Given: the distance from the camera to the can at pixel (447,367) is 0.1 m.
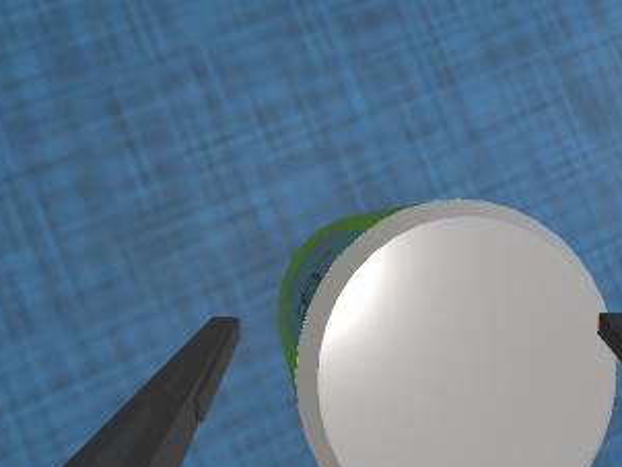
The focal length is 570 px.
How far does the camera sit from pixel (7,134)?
~0.18 m
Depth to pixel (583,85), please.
~0.197 m
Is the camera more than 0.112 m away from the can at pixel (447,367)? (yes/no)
No
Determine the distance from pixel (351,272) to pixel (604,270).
~0.141 m
